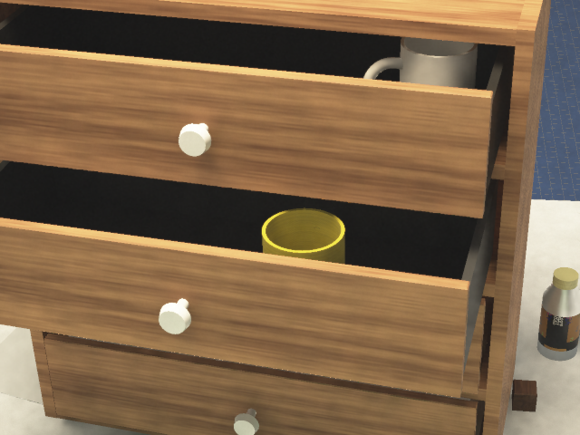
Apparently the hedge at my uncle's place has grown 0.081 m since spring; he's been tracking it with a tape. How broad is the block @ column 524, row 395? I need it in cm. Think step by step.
Distance from the camera: about 134.7 cm
Opposite edges: (512, 396), (536, 396)
Apparent size = 536 - 512 = 24 px
Focal length: about 1160 px
Actual size = distance from the camera * apparent size / focal length = 134.7 * 24 / 1160 = 2.8 cm
